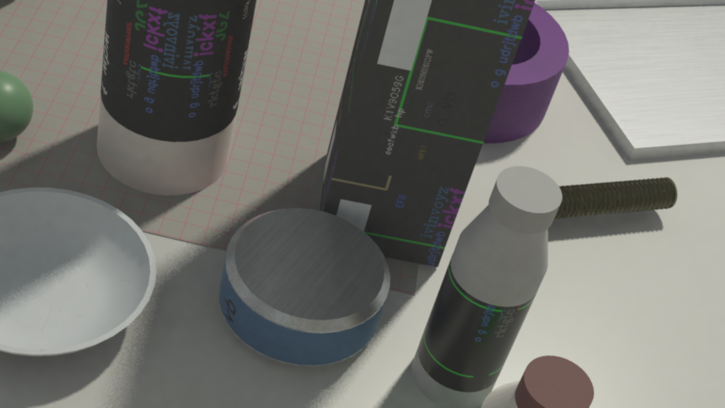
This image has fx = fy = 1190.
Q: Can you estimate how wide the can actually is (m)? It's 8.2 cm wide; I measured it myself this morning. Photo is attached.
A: 0.082
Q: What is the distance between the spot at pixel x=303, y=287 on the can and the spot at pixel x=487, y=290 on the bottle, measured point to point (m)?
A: 0.099
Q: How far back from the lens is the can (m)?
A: 0.587
